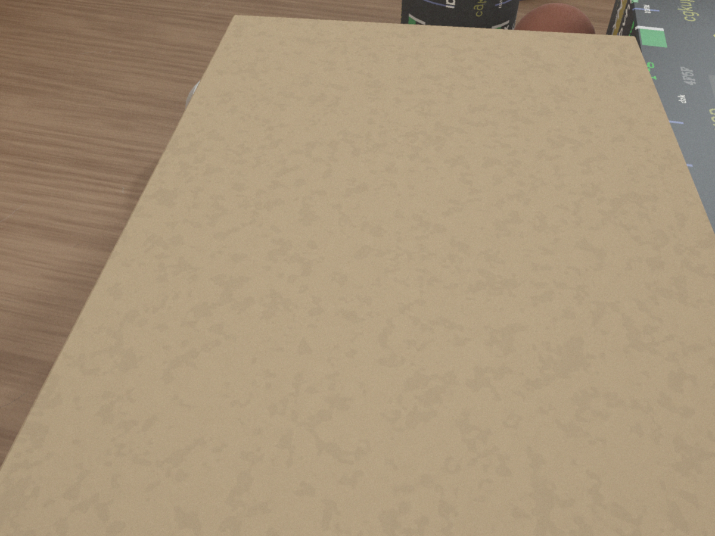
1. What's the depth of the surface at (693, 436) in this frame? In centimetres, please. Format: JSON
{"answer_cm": 12.3}
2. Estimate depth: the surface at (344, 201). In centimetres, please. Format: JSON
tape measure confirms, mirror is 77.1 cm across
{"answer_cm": 17}
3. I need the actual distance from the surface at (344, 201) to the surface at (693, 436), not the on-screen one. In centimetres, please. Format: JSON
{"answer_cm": 9.3}
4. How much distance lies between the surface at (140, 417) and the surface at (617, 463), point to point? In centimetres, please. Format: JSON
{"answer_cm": 8.7}
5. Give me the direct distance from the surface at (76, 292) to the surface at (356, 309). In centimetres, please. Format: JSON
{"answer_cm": 17.7}
